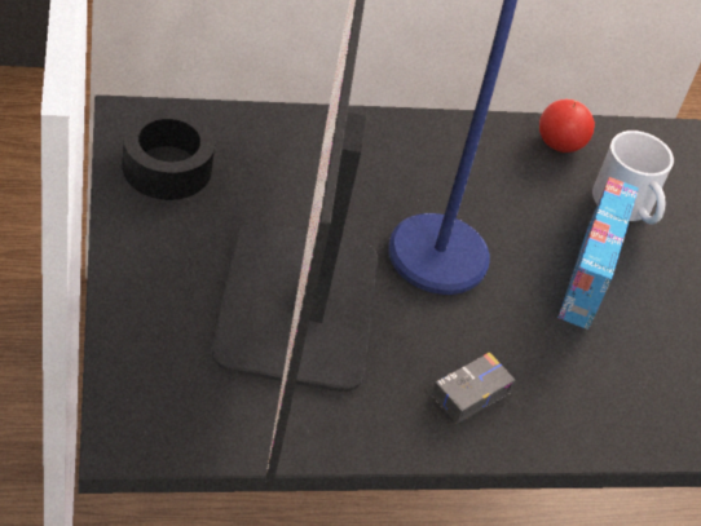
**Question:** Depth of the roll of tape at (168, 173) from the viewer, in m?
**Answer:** Somewhere near 1.55 m.

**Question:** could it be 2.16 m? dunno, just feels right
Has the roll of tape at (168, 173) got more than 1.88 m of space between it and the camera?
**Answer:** No

